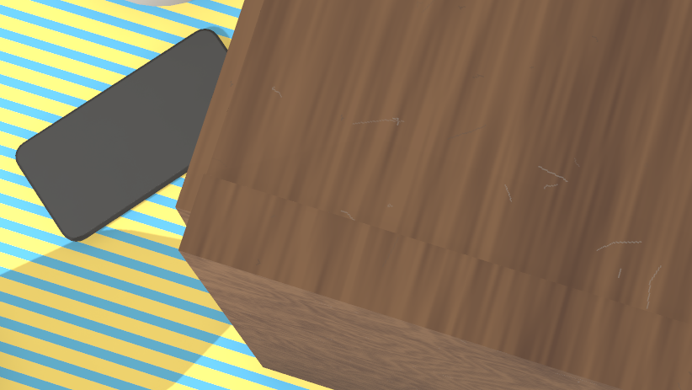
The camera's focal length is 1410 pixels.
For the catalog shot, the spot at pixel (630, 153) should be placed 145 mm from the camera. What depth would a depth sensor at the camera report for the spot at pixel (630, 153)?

295 mm

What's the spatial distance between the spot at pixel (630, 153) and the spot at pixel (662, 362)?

43 mm

